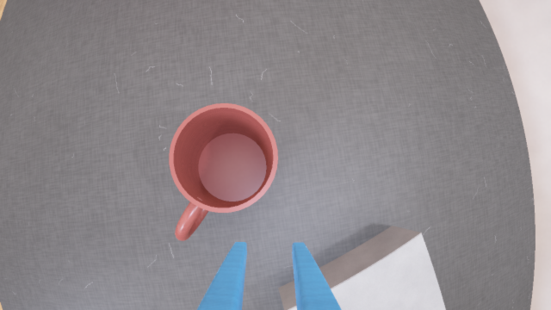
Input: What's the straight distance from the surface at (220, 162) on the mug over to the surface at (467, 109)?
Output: That's roughly 31.3 cm.
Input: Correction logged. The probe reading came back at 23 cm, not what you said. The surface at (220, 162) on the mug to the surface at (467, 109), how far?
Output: 23 cm
